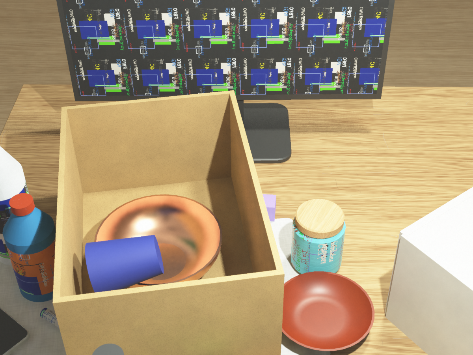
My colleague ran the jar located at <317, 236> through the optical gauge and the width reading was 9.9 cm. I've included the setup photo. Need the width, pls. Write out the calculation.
Actual span ≈ 9.9 cm, as given
No estimate is needed, so the answer is 9.9 cm.
